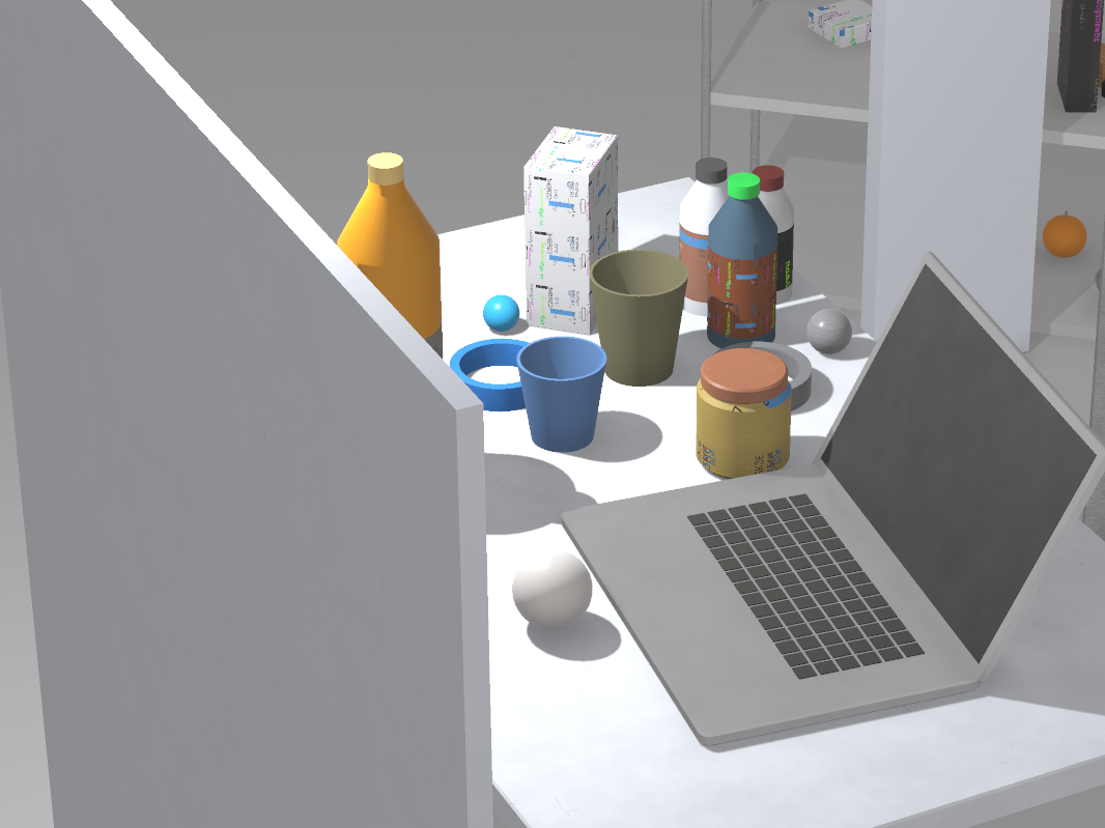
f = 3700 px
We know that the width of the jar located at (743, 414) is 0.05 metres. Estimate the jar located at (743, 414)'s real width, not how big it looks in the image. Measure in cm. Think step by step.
Actual size ≈ 5.0 cm (your figure)
There's nothing to calculate: the width is 5.0 cm.
